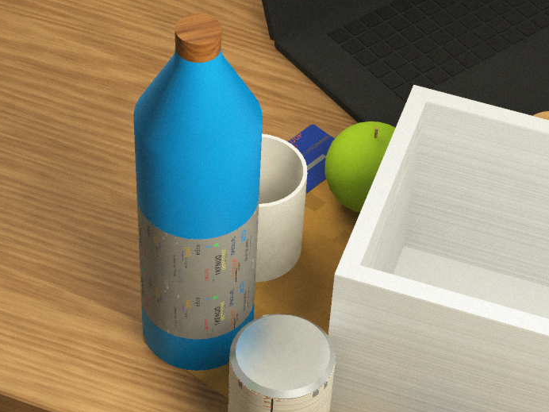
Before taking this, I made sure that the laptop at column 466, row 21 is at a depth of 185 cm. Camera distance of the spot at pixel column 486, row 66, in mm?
Approx. 1800 millimeters
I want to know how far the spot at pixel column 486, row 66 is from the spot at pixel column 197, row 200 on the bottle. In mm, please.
Approx. 586 millimeters
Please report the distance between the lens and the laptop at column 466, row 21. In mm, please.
1850 millimeters
